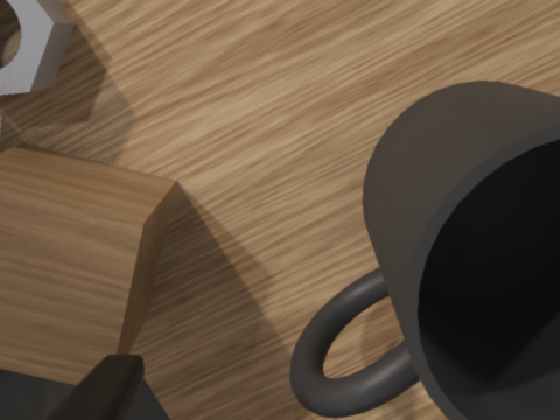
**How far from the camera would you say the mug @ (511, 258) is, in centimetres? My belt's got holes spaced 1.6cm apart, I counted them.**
23.7cm or so.

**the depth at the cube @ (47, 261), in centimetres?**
Close to 18.9cm.

